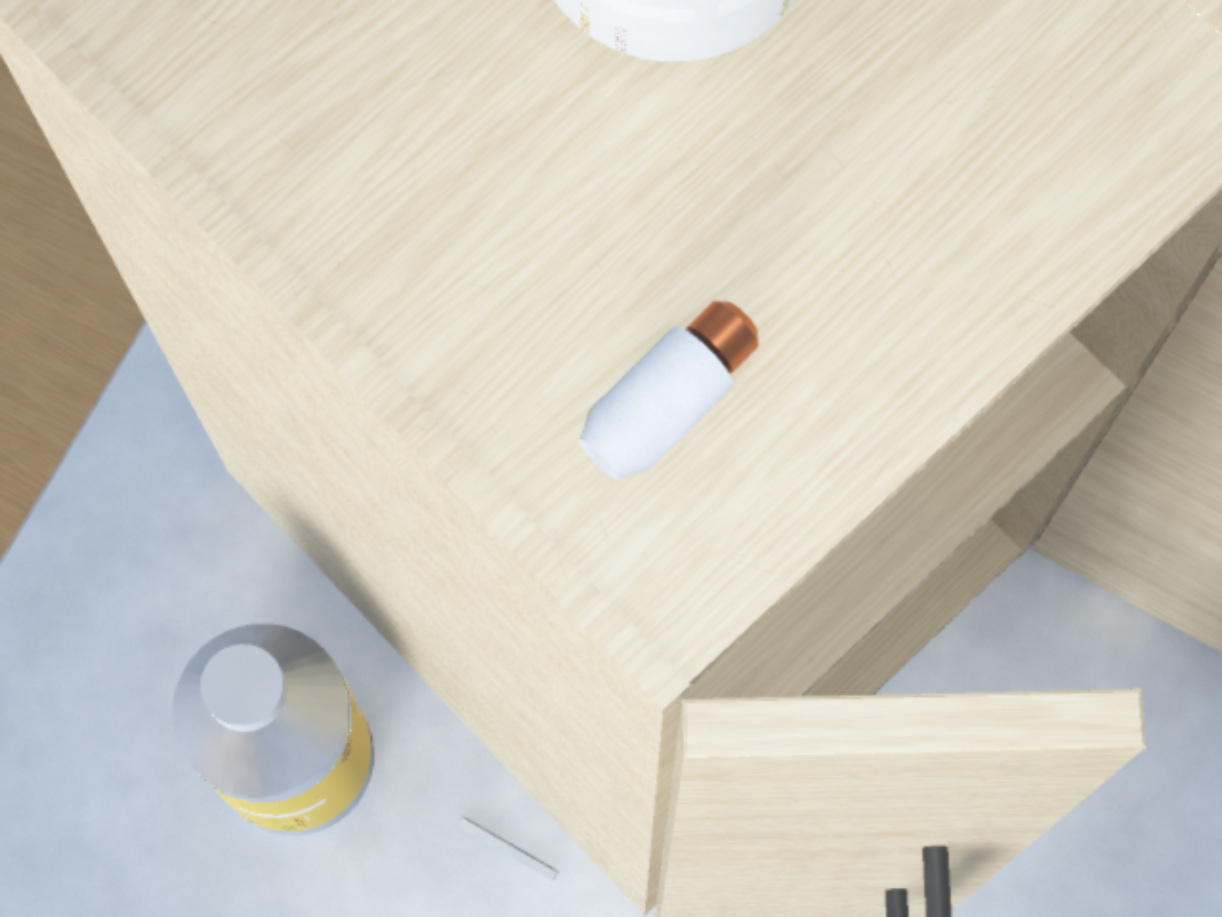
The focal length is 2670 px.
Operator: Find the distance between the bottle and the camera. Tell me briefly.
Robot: Roughly 0.988 m from the viewpoint.
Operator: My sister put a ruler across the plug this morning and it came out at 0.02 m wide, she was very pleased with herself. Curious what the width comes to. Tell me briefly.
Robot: 0.02 m wide.
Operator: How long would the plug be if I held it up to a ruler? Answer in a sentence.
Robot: It's 0.051 m long.
